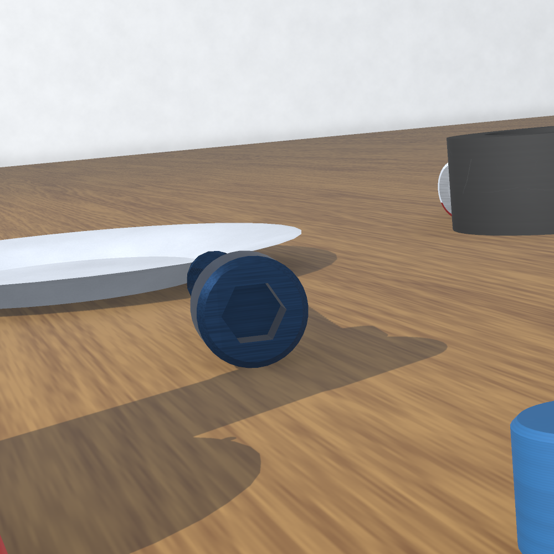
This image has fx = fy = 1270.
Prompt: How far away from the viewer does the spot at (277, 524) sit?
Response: 215 mm

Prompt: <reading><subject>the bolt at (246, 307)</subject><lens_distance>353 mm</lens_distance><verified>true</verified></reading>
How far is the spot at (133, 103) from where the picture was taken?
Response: 2901 mm

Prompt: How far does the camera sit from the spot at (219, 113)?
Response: 2962 mm

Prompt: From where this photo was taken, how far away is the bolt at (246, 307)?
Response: 353 mm

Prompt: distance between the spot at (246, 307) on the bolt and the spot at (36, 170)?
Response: 2065 mm

